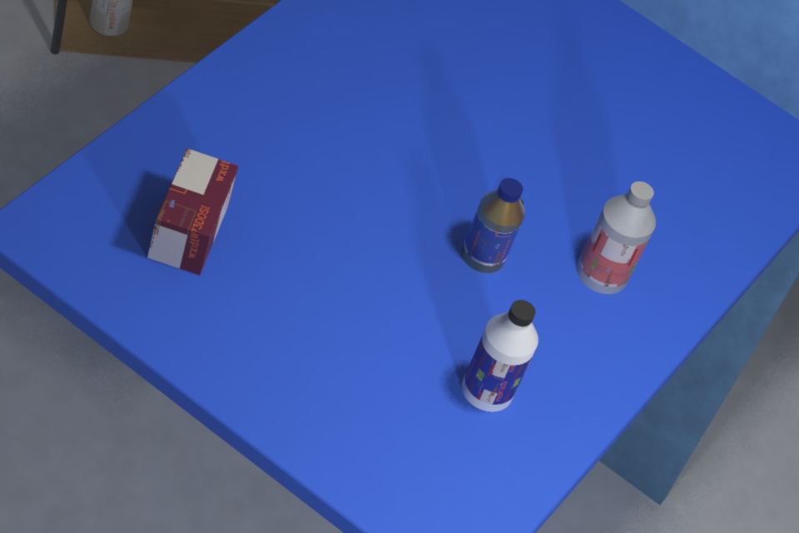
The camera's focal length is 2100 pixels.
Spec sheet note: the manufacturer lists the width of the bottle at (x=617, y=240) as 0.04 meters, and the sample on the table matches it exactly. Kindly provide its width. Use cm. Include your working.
Actual size = 4.0 cm (as stated)
Answer: 4.0 cm
